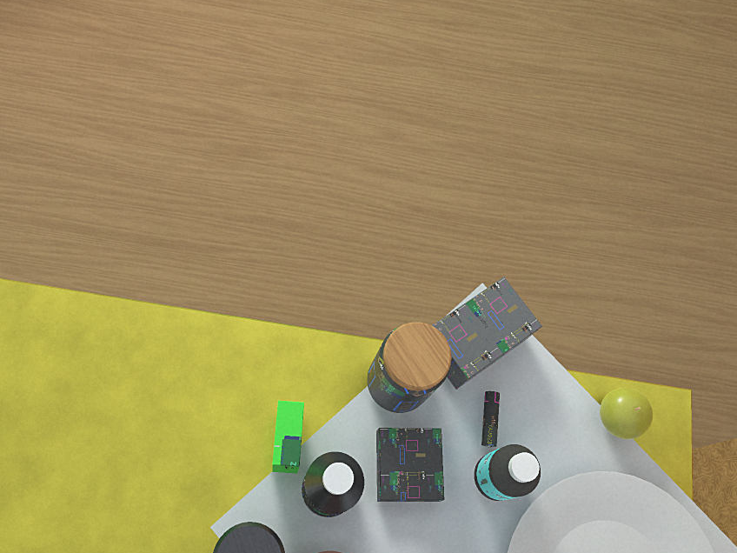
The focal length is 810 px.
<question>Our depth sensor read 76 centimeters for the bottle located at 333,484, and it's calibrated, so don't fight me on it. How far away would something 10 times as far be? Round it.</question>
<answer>760 centimeters</answer>
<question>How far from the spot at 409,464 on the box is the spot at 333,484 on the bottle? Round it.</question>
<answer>16 centimeters</answer>
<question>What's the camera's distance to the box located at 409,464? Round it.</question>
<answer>89 centimeters</answer>
